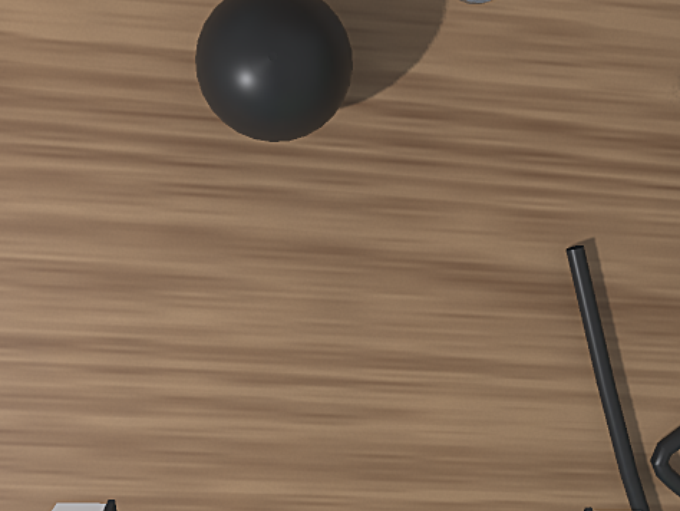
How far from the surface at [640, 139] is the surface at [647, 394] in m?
0.077
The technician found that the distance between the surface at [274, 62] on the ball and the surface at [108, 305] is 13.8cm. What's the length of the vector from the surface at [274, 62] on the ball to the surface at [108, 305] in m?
0.138
